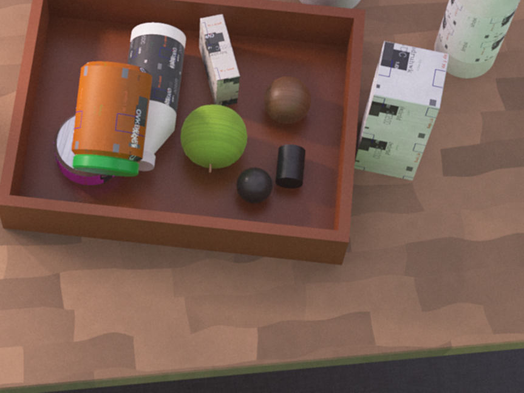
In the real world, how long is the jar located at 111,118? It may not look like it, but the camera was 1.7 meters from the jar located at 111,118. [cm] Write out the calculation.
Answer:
Depth = 170.0 cm, as given
Edges: (104, 173), (118, 62)
Size in the image = sqrt((118 - 104)^2 + (173 - 62)^2) = 112 px
Focal length: about 1510 px
Physical size = depth * size in the image / focal length = 170.0 * 112 / 1510 = 12.6 cm
